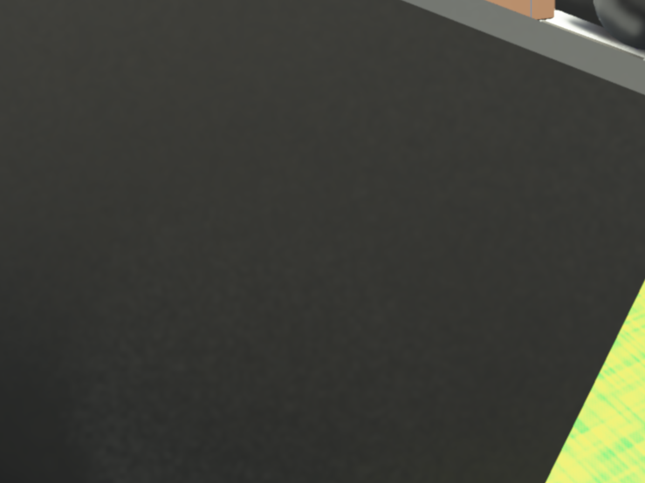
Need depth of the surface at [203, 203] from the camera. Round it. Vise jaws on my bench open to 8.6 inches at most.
Depth: 9 inches.
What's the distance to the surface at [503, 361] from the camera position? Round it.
Estimated at 9 inches.
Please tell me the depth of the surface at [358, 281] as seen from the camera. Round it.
The depth is 9 inches.
